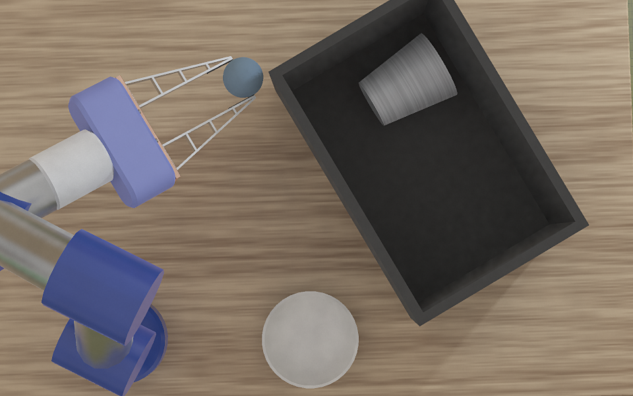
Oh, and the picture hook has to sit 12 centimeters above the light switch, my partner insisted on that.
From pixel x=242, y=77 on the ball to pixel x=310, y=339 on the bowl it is 31.7 centimeters.
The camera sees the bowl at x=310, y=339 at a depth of 155.2 centimeters.
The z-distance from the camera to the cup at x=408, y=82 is 148.9 centimeters.
